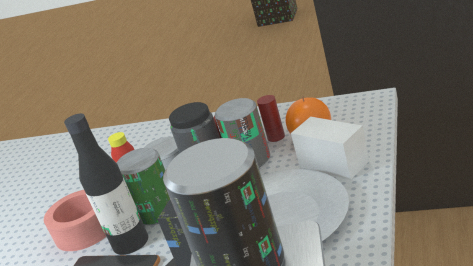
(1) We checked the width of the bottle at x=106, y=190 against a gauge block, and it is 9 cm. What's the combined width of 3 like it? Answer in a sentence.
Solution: It works out to 27 cm.
